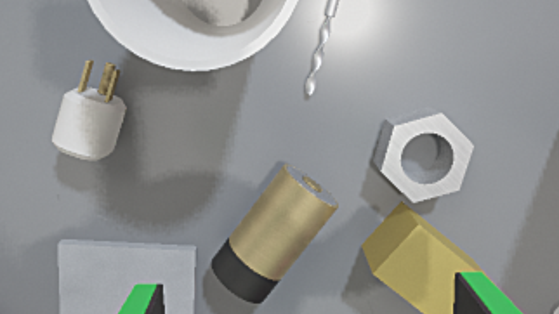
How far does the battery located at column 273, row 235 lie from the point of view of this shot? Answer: about 245 millimetres
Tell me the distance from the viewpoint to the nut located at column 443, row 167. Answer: about 260 millimetres
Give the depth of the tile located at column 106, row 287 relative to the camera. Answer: about 279 millimetres
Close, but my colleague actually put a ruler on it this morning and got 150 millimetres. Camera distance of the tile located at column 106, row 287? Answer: 150 millimetres
